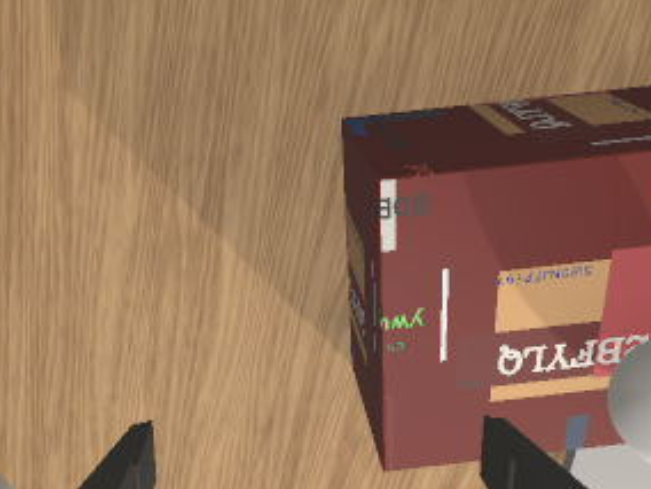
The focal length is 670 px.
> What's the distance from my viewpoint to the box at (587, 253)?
It's about 28.6 centimeters away.
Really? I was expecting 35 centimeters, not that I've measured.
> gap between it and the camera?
28.6 centimeters.
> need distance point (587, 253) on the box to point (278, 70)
roughly 16.2 centimeters
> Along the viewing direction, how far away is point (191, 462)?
I'd estimate 42.1 centimeters.
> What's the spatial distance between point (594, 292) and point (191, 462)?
It comes to 26.5 centimeters.
